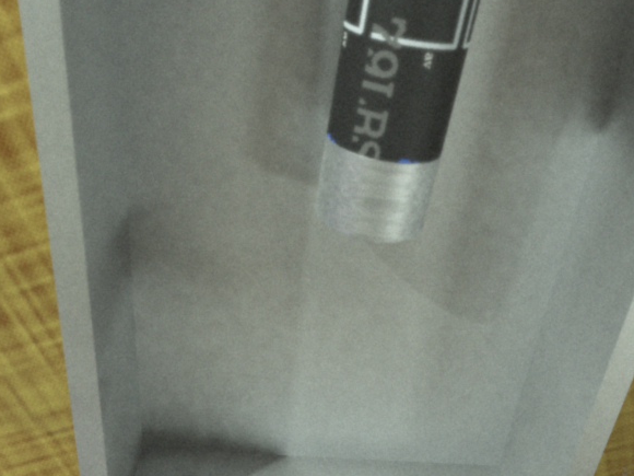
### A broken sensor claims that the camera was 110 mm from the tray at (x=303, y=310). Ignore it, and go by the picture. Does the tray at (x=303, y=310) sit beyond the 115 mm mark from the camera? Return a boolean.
True

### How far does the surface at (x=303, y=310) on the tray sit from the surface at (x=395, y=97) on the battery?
It comes to 60 mm.

